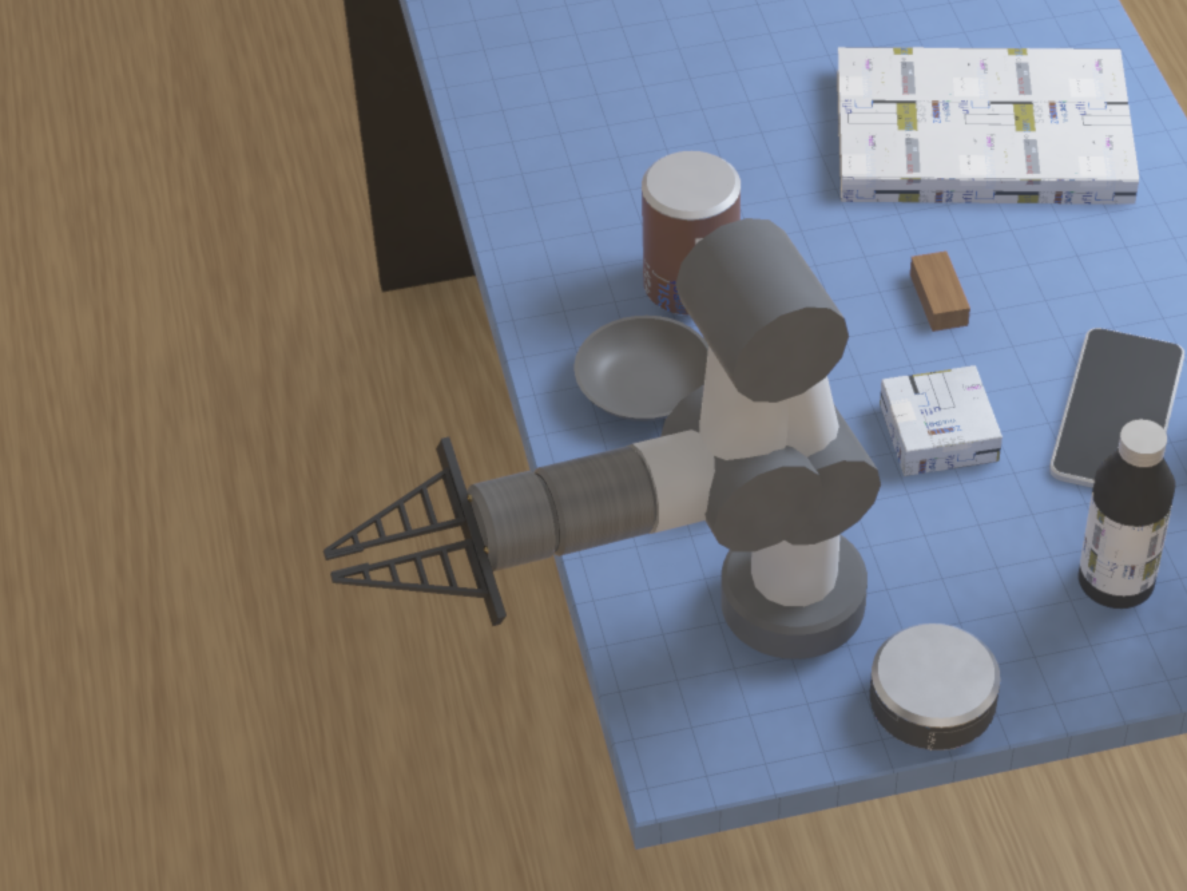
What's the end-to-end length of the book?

Around 0.8 ft, longest side.

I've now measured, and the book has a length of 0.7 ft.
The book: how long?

0.7 ft.

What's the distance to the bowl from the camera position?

5.8 ft from the camera.

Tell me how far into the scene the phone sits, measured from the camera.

It's 5.7 ft away.

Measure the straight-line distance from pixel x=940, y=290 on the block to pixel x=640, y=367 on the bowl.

It comes to 0.7 ft.

